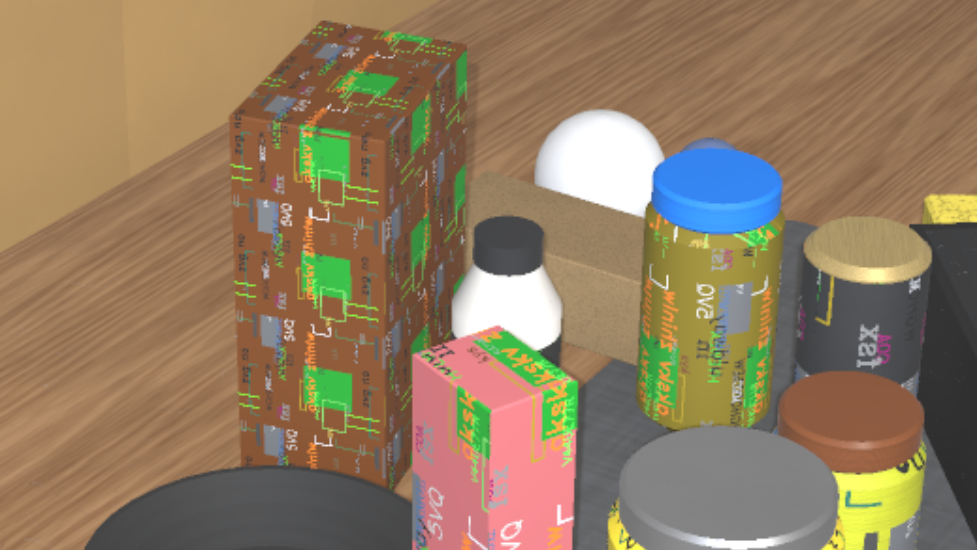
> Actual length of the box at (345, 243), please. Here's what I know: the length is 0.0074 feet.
It looks closer to 0.6 feet, so I'd double-check that 0.0074 feet.
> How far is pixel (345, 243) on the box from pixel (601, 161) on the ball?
Approx. 0.8 feet.
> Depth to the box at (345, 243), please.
Approx. 3.9 feet.
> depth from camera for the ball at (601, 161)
Approx. 4.7 feet.
